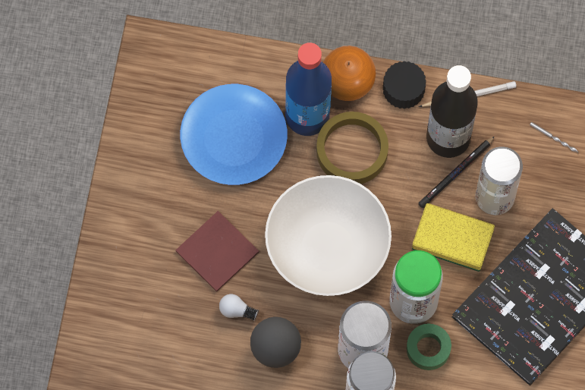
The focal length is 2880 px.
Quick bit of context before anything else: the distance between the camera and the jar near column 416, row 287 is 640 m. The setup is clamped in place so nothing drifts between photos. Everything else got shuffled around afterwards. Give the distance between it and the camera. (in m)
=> I think there's been a mix-up: it looks like 3.68 m, not 640 m.
